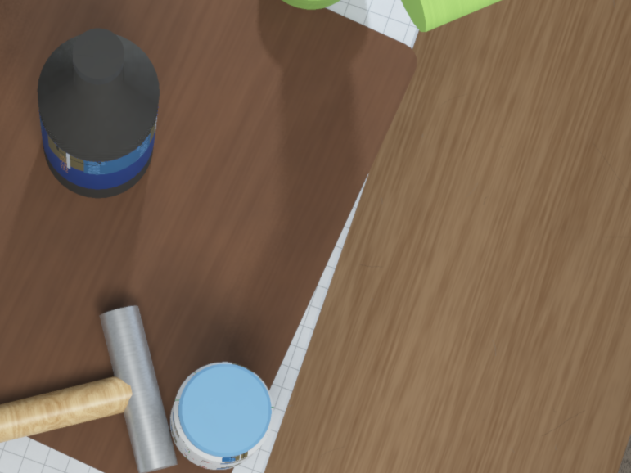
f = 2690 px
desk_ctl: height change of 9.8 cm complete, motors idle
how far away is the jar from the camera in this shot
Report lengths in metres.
1.71
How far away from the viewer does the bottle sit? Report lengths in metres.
1.63
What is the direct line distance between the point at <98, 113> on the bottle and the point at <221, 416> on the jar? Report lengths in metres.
0.22
